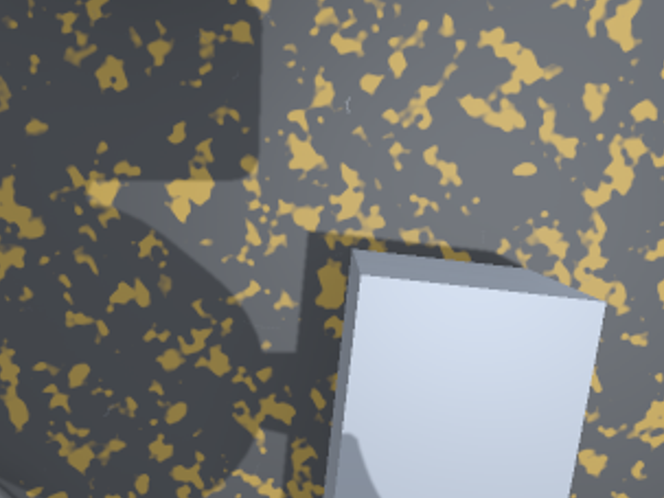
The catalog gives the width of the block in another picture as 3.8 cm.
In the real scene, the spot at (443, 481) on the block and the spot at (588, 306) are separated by 4.5 cm, point to point.
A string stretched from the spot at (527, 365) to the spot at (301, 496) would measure 9 cm.
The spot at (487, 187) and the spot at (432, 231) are 1.8 cm apart.
